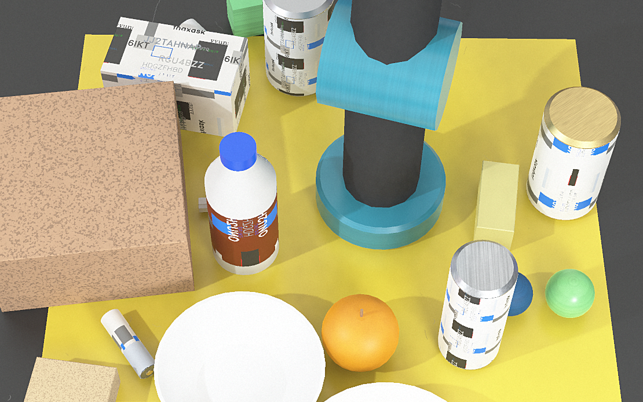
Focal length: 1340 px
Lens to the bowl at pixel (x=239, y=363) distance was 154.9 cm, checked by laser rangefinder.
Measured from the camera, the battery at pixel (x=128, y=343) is 154.1 cm away.
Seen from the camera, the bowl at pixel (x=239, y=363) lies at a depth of 154.9 cm.
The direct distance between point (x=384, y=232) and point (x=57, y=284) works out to 39.1 cm.
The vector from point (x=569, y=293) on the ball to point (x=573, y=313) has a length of 2.7 cm.
